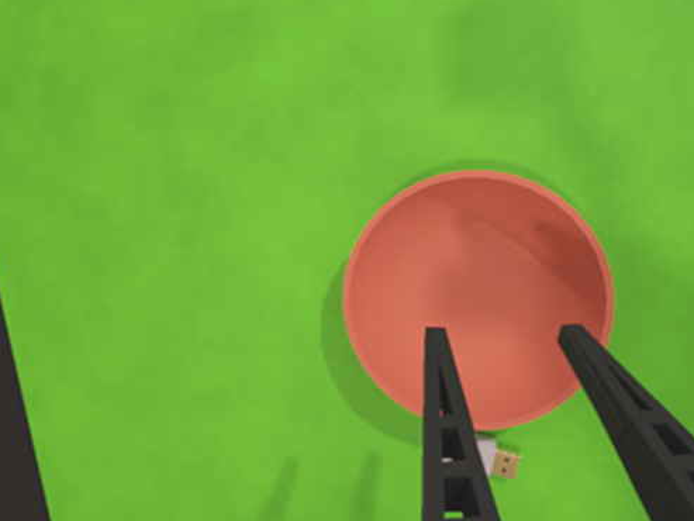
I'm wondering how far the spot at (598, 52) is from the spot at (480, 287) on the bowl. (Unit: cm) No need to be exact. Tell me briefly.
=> Estimated: 12 centimeters.
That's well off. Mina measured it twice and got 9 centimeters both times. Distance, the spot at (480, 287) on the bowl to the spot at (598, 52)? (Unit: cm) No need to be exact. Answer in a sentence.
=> It comes to 9 centimeters.
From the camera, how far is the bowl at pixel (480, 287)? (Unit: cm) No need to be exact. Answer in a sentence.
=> It's 17 centimeters away.
